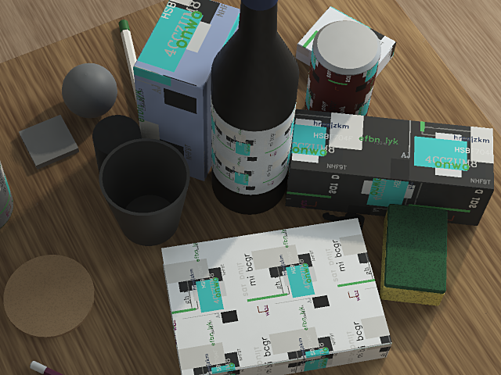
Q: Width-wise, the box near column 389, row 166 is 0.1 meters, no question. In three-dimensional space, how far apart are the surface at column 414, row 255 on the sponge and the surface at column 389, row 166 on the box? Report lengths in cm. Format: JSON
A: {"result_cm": 10.3}
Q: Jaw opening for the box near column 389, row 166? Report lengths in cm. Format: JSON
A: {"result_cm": 10}
